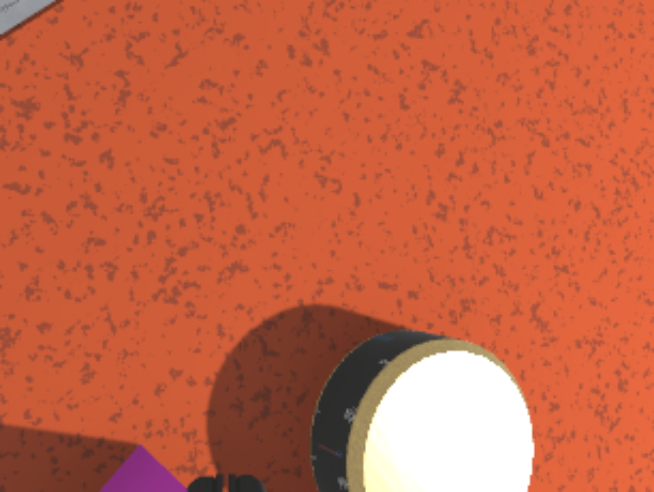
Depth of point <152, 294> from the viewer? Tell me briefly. It's 27 centimetres away.
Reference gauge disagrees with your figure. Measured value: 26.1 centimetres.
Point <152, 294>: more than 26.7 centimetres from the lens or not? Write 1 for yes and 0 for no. 0
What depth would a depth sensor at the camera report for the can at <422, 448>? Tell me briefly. It's 27.8 centimetres away.
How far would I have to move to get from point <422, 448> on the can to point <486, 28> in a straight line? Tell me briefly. I get 17.8 centimetres.
